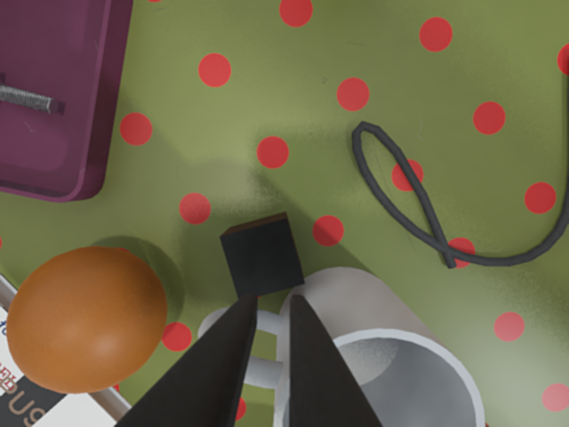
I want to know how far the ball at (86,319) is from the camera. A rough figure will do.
approx. 14 centimeters
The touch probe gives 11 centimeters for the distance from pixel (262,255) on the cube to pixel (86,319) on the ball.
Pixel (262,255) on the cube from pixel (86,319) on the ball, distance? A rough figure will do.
11 centimeters
